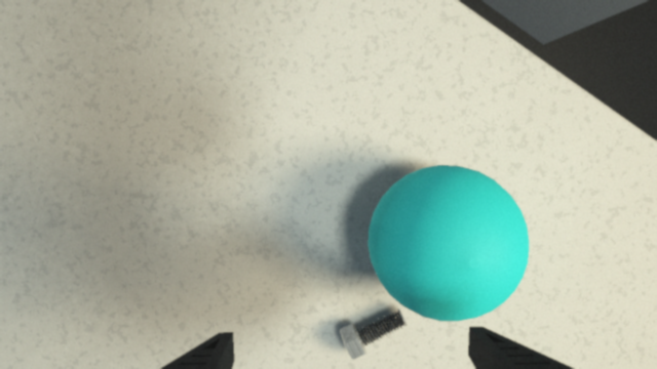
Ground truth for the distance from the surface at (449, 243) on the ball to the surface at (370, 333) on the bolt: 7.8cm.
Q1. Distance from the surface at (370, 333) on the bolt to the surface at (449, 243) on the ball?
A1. 7.8cm.

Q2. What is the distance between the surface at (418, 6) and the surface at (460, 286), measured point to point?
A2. 12.7cm.

